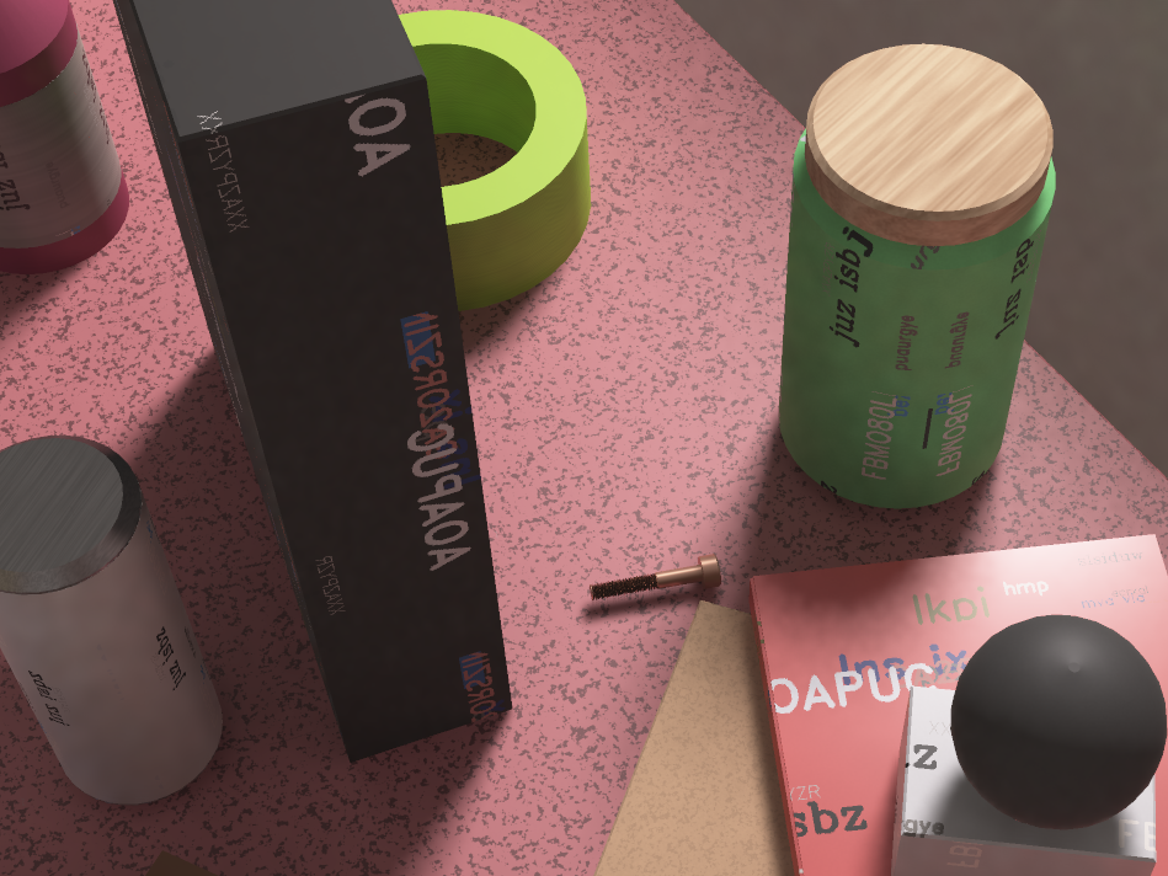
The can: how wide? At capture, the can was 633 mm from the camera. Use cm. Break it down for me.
Depth ≈ 63.3 cm (from the question)
Opposite edges: (8, 661), (173, 578)
Apparent size = √((173 − 8)² + (661 − 578)²) = 185 px
Focal length ≈ 2090 px
True size = depth × apparent size / focal length = 63.3 × 185 / 2090 = 5.6 cm
